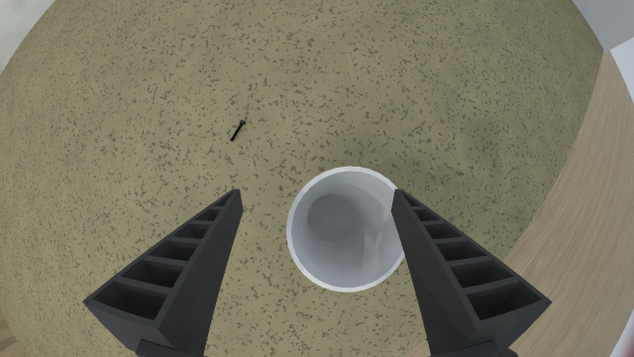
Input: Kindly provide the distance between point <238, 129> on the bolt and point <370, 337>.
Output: 28.1 cm
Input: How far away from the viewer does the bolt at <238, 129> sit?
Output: 25.7 cm
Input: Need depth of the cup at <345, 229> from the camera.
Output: 25.5 cm
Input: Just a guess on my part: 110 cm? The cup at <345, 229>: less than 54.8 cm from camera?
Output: yes
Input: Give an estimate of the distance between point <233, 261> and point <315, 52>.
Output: 25.6 cm
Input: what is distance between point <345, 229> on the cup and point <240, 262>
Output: 11.7 cm
